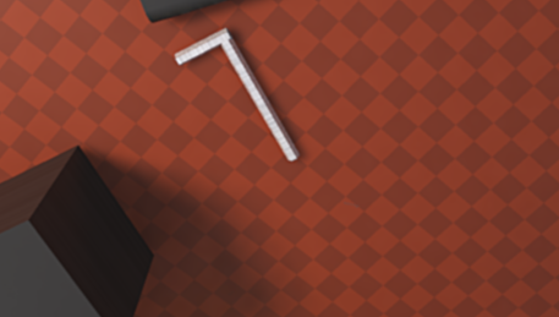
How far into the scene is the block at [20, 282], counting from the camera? 20 cm
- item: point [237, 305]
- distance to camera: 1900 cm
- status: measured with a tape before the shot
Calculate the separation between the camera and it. About 25.7 cm, going by the photo. Is 1900 cm a typo?
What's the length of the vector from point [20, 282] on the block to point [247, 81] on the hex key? 8.2 cm
